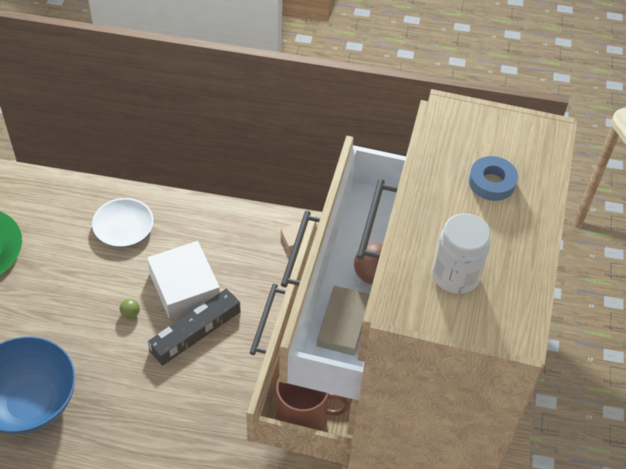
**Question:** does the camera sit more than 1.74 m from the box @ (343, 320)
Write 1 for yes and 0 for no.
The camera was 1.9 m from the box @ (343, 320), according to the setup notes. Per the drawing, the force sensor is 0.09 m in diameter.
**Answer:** 1

